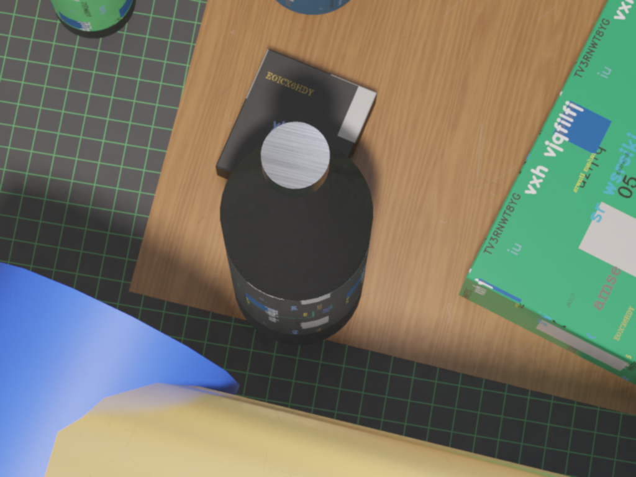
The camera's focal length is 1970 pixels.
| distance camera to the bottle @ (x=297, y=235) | 93 cm |
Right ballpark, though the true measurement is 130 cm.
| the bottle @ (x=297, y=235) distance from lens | 130 cm |
